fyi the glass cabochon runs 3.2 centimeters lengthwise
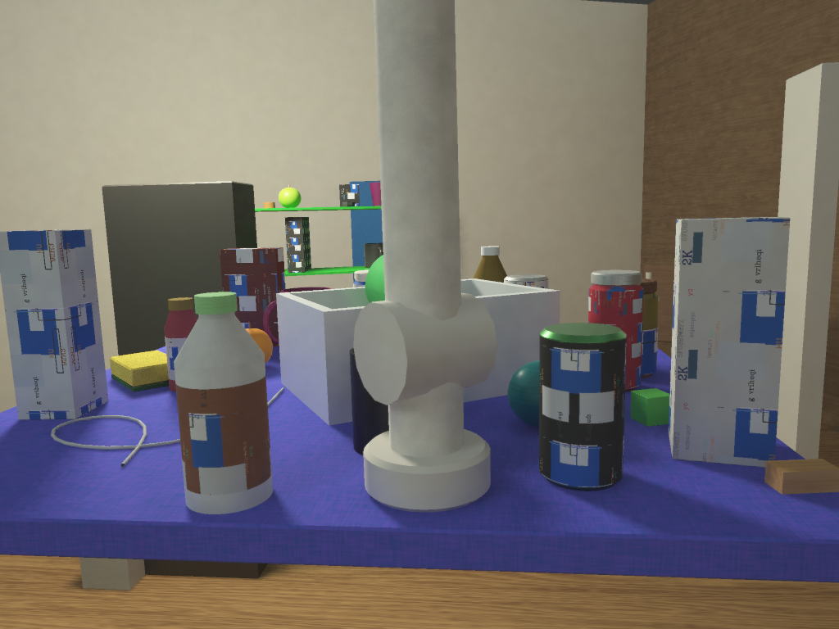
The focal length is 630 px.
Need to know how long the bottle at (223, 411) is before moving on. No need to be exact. around 16 centimeters
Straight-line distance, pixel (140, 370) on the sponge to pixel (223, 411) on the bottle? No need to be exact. around 42 centimeters
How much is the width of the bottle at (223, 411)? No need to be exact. around 6 centimeters
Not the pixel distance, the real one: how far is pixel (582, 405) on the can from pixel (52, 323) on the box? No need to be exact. around 56 centimeters
